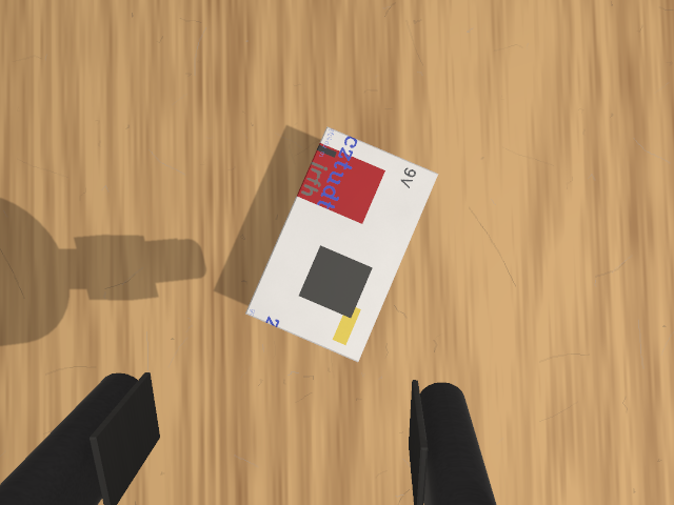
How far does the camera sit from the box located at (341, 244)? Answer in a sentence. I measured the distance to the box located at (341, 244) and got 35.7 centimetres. The depth of the box located at (341, 244) is 35.7 centimetres.
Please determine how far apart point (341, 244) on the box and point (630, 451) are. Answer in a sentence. The 3D distance between point (341, 244) on the box and point (630, 451) comes to 31.8 centimetres.
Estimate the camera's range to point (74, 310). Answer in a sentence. Point (74, 310) is at a depth of 42.4 centimetres.
